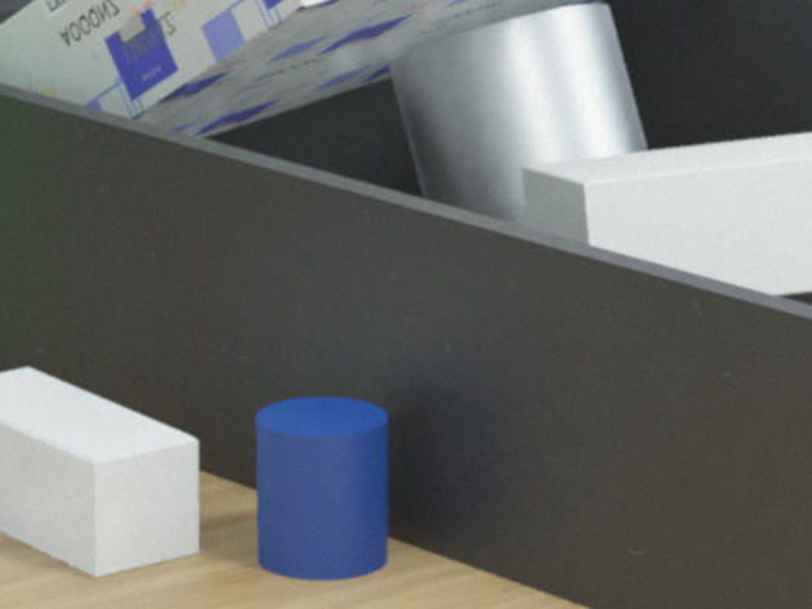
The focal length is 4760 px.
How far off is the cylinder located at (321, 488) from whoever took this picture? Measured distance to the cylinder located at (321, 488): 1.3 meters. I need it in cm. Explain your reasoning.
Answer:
Distance ≈ 130.0 cm (your figure)
There's nothing to calculate: the depth is 130.0 cm.
